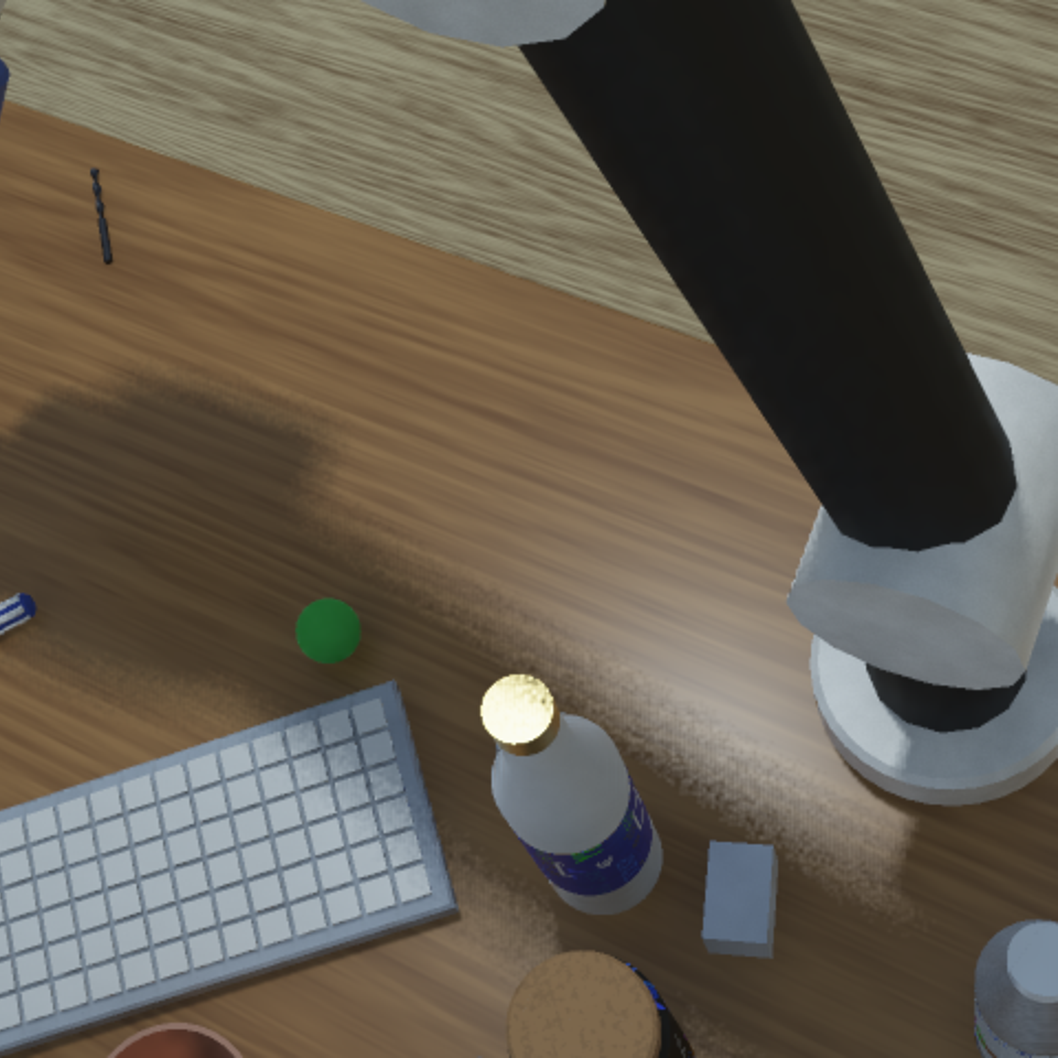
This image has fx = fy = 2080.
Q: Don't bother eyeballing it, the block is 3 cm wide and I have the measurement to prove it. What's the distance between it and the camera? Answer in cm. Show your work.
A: True size ≈ 3.0 cm (given)
Opposite edges: (707, 897), (775, 902)
Size in the image = √((775 - 707)² + (902 - 897)²) = 68 px
Distance = focal length × true size / size in the image = 2080 × 3.0 / 68 = 91.8 cm
